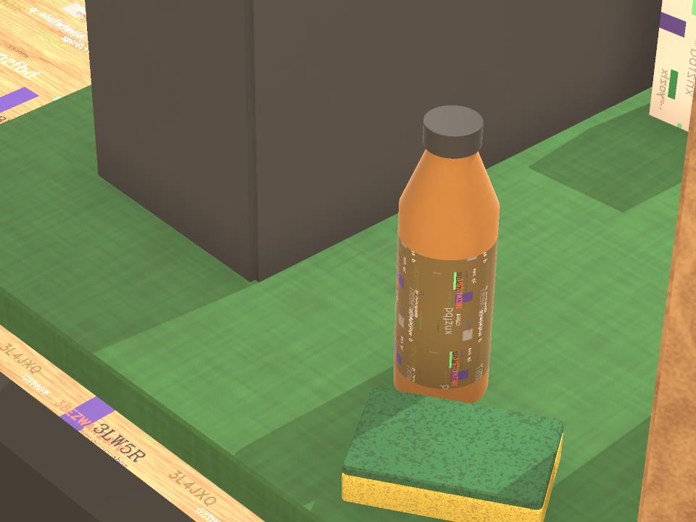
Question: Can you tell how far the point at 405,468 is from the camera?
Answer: 97.8 centimetres.

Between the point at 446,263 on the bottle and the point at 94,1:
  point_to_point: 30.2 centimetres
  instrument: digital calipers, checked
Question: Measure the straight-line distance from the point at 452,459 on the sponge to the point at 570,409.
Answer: Straight line: 10.1 centimetres.

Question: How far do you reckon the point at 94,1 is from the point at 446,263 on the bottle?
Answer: The answer is 30.2 centimetres.

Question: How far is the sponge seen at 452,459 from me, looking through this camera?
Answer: 98.5 centimetres from the camera.

